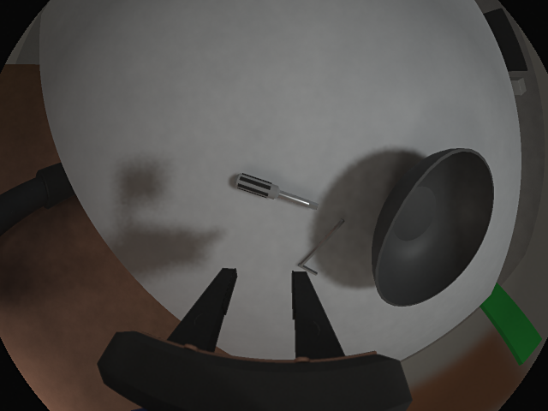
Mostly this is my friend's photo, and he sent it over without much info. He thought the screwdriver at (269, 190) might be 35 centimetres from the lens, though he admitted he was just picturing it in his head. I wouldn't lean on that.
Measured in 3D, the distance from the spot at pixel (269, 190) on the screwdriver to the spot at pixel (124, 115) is 20.2 centimetres.
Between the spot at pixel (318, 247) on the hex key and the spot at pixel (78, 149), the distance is 38.6 centimetres.
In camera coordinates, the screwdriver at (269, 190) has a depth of 18 centimetres.
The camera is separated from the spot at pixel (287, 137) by 17.5 centimetres.
